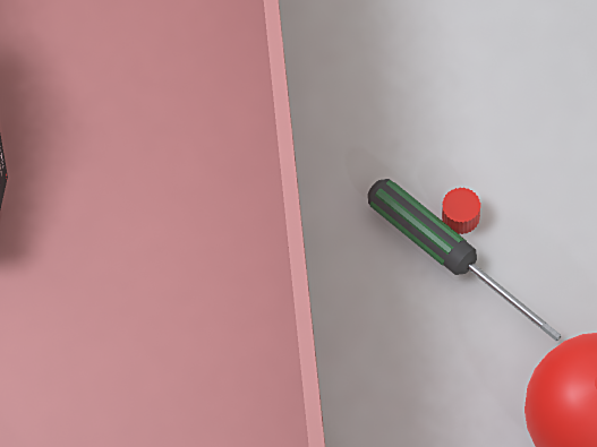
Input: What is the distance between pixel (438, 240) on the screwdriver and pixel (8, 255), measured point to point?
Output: 0.208 m.
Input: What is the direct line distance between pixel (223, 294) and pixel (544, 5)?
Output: 0.226 m.
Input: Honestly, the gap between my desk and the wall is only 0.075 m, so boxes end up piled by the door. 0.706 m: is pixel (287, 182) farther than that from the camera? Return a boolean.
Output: True
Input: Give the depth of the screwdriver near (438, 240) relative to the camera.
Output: 1.028 m.
